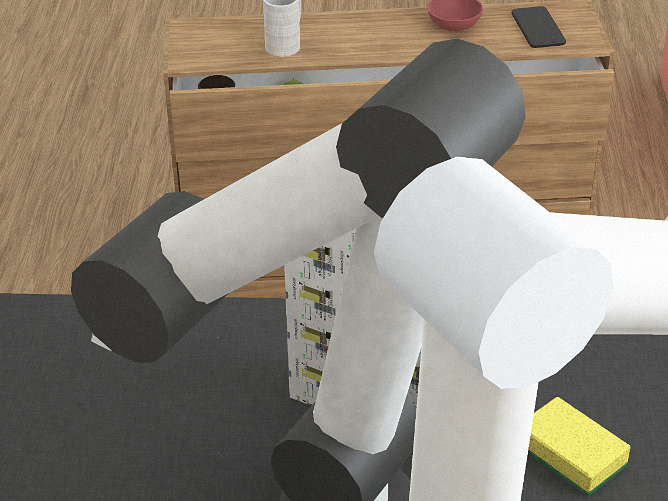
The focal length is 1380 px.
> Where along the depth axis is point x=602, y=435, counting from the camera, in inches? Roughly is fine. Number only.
59
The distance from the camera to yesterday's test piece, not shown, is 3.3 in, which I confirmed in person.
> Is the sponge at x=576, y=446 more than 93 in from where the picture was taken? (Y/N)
N.
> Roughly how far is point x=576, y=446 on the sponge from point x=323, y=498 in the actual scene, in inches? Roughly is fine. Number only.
12
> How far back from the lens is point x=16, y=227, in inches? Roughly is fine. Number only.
133
